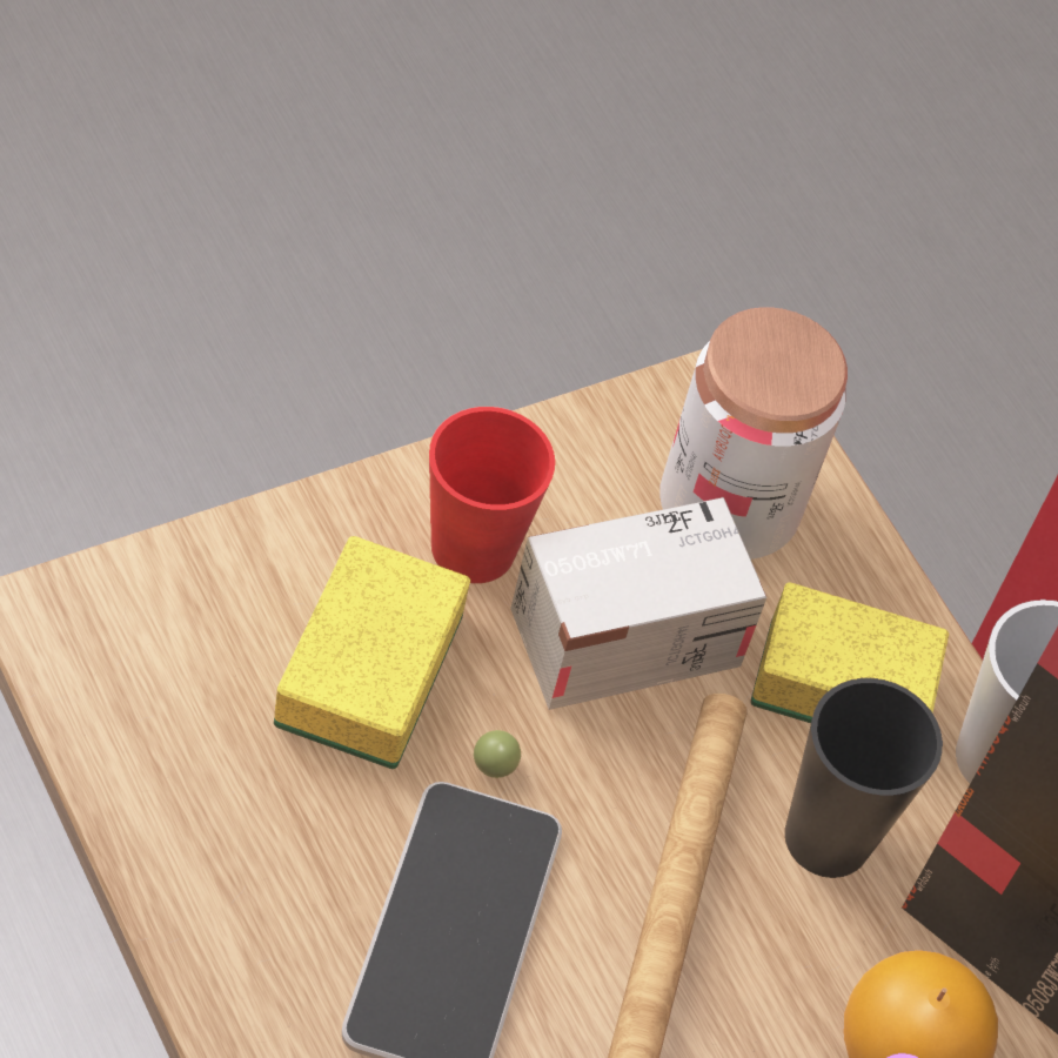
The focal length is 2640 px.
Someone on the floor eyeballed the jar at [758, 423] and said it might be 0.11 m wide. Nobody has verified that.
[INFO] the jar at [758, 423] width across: 0.08 m
